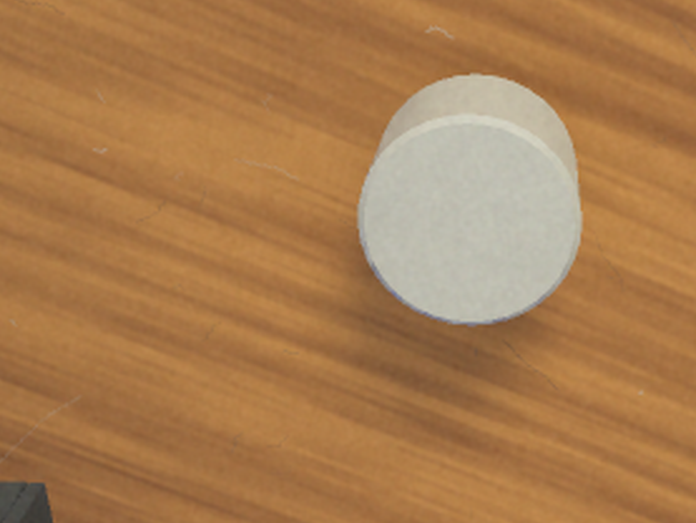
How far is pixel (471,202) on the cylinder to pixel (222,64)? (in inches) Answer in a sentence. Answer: Going straight from pixel (471,202) on the cylinder to pixel (222,64) covers 2.3 in.
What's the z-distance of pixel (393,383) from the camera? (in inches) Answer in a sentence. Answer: The distance from the camera to pixel (393,383) is 10.1 in.
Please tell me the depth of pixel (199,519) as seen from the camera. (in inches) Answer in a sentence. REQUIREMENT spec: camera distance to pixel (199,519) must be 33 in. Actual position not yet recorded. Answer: The range from the camera to pixel (199,519) is 10.9 in.
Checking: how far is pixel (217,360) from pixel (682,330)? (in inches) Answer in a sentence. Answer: Going straight from pixel (217,360) to pixel (682,330) covers 3.8 in.
